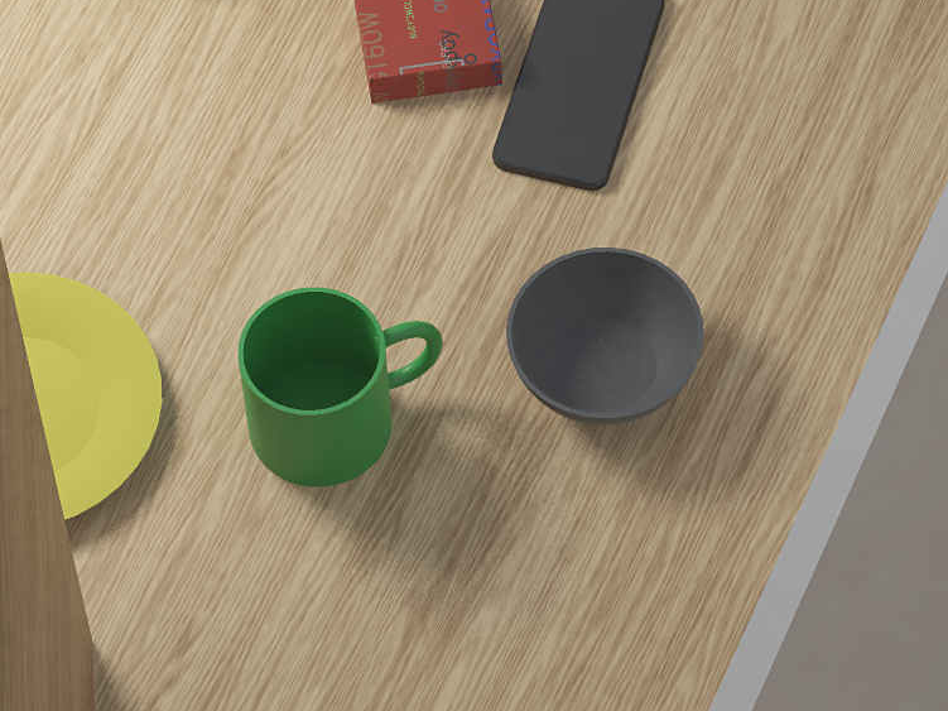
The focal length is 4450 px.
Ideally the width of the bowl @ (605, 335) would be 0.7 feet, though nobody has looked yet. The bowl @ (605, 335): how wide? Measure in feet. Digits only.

0.4

